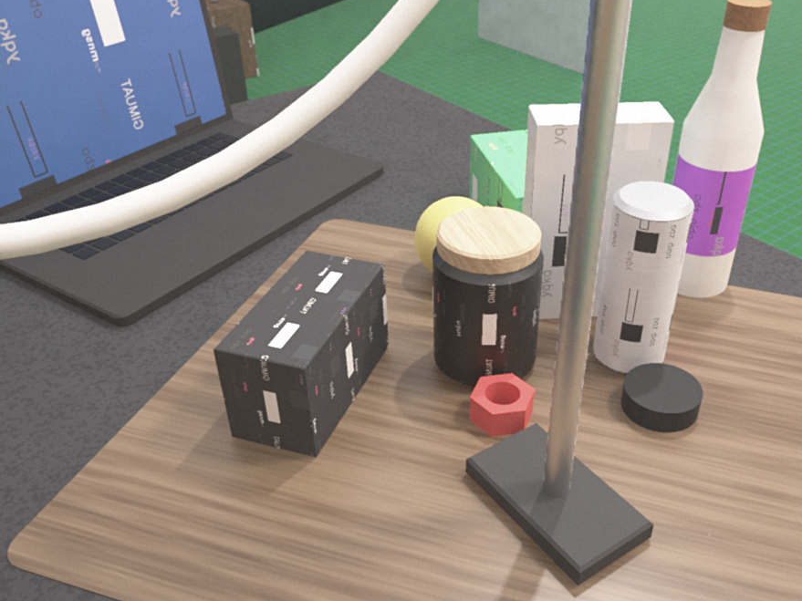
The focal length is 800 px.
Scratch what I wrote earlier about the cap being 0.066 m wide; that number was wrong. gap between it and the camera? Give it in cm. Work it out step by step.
True size ≈ 5.2 cm
Edges: (622, 389), (700, 405)
Apparent size = √((700 - 622)² + (405 - 389)²) = 80 px
Distance from the camera = focal length × true size / apparent size = 800 × 5.2 / 80 = 52.0 cm
